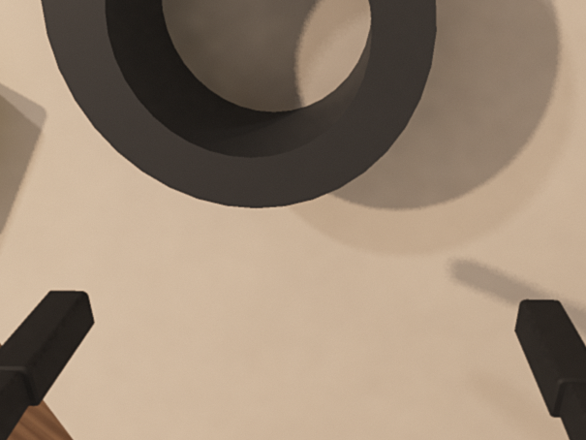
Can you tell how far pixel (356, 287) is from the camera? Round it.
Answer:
0.25m
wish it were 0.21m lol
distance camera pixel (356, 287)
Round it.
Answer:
0.25m
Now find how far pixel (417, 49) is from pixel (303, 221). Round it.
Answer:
0.1m
